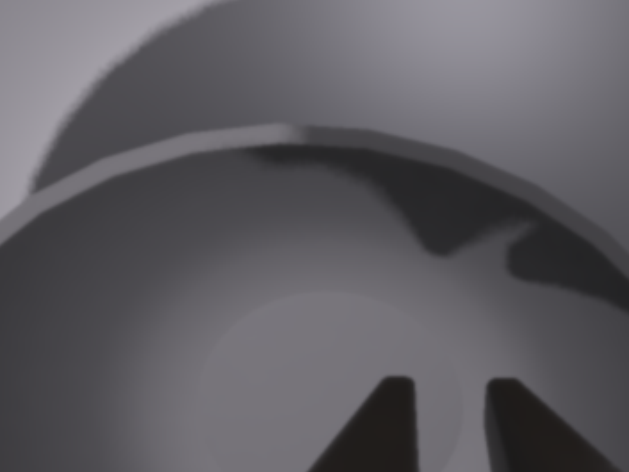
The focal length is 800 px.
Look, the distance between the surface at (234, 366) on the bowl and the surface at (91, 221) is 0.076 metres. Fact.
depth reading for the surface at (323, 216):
0.232 metres
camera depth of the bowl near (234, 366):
0.262 metres
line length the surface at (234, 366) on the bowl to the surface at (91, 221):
0.076 metres
